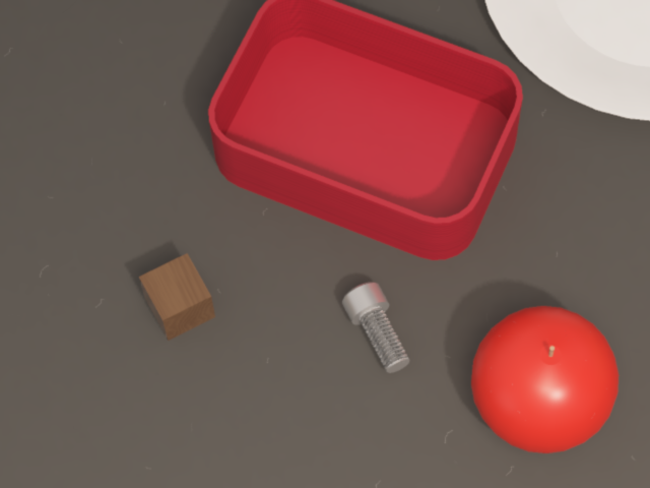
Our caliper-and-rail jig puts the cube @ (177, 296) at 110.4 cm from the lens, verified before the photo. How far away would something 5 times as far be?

552 cm

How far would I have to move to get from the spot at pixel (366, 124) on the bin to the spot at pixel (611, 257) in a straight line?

~17.6 cm

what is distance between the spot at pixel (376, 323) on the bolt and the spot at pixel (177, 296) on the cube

~11.9 cm

